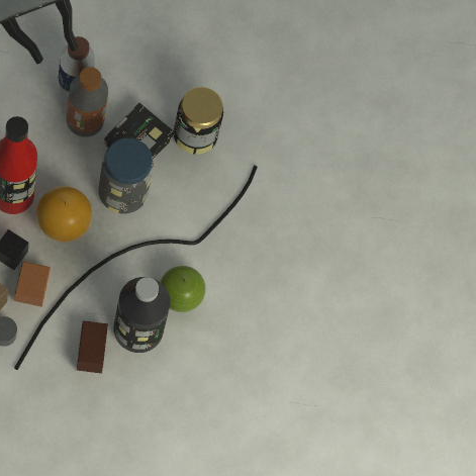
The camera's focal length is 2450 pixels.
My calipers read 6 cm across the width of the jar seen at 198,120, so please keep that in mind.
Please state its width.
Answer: 6 cm
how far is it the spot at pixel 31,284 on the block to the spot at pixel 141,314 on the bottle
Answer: ~18 cm
